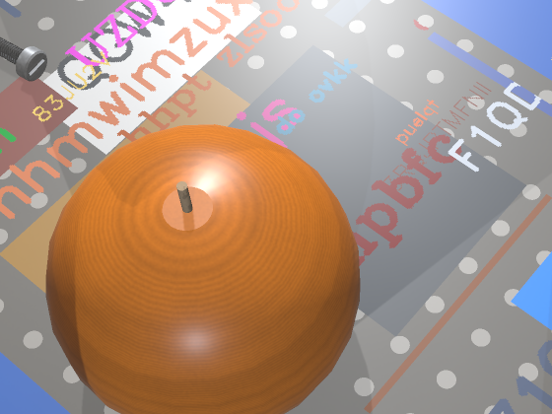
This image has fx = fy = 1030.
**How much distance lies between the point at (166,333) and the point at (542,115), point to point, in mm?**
roughly 169 mm

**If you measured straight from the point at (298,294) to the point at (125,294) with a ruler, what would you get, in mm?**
roughly 41 mm

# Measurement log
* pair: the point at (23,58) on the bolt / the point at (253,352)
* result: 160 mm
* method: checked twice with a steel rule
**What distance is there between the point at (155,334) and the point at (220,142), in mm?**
roughly 52 mm

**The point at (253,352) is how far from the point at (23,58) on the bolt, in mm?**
160 mm

